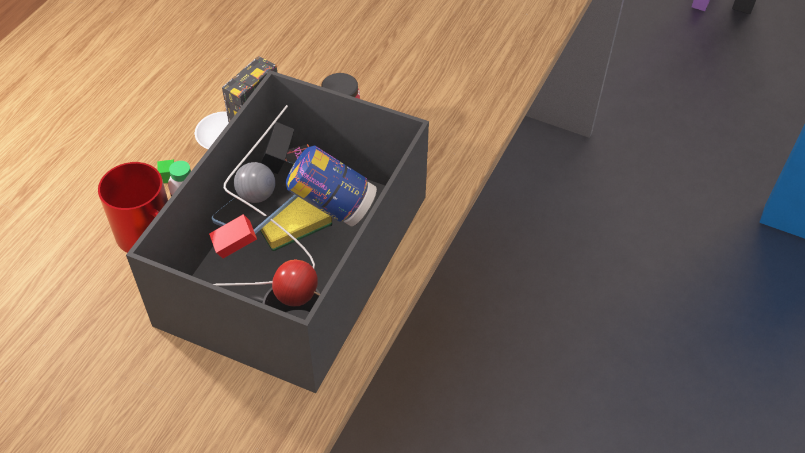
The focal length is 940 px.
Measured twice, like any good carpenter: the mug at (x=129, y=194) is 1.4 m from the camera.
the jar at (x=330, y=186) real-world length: 0.1 m.
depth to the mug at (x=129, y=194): 1.4 m.
